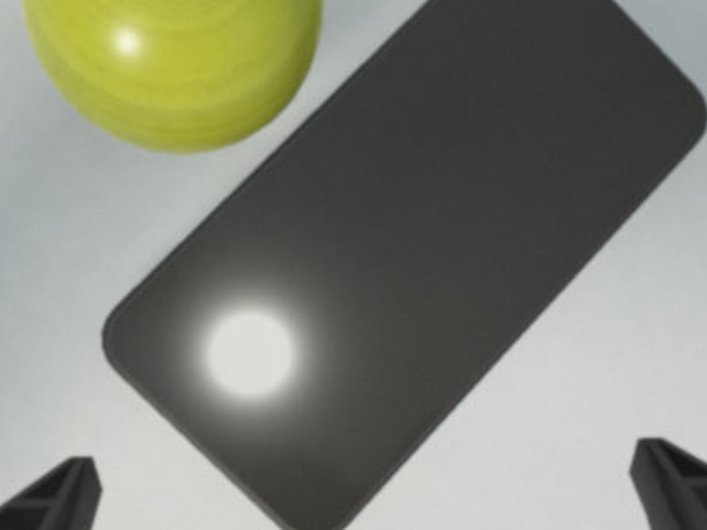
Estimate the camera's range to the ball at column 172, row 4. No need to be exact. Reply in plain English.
Around 0.13 meters.
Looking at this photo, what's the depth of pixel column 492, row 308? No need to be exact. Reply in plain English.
About 0.18 meters from the camera.
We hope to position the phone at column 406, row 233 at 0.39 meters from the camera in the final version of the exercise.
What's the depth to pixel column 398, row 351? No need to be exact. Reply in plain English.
It's about 0.18 meters away.
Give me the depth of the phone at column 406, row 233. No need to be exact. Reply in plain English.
Close to 0.18 meters.
